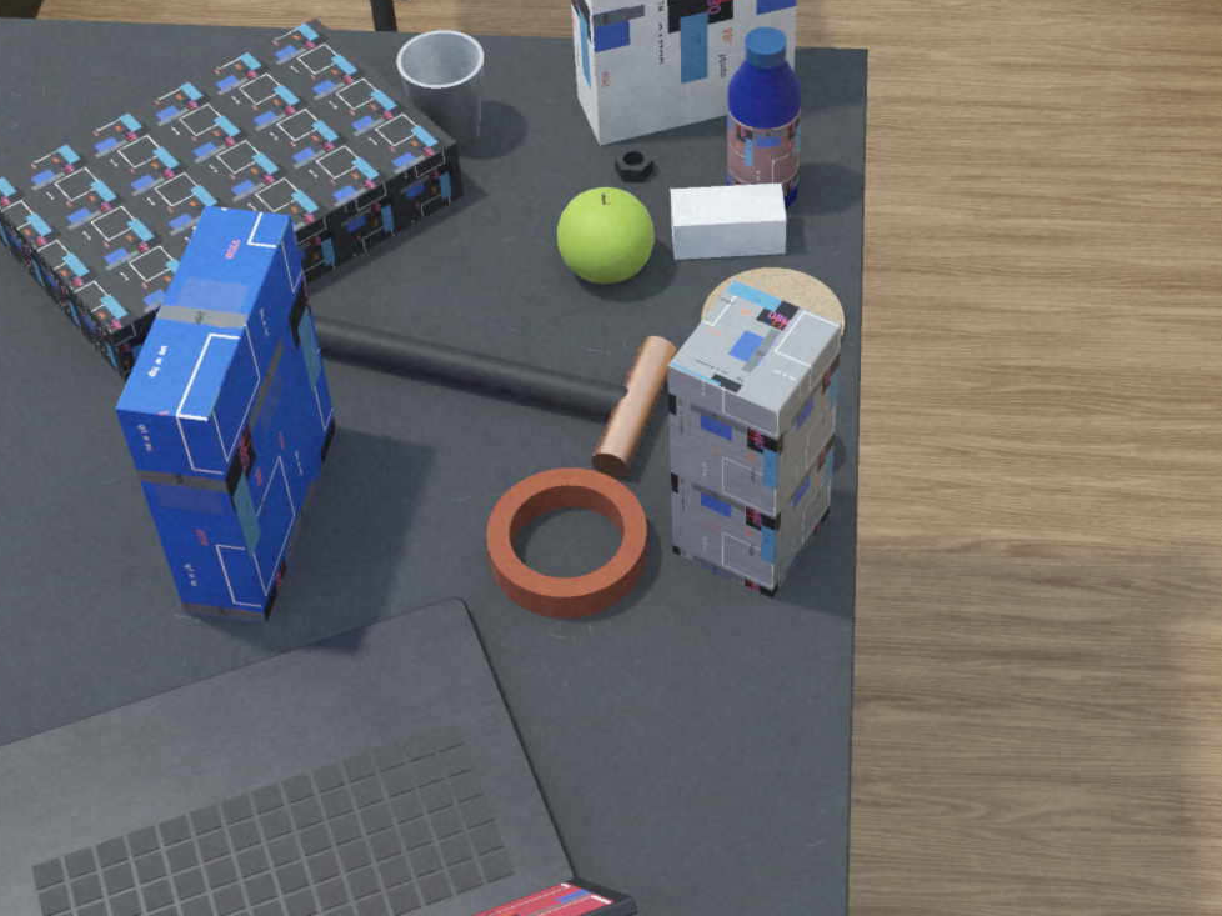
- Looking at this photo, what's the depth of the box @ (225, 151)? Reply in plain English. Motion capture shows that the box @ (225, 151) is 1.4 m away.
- The camera is 1.4 m from the box @ (225, 151).
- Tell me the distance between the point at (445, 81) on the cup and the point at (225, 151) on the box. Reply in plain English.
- Straight line: 0.17 m.
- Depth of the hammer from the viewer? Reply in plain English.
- The camera is 1.31 m from the hammer.
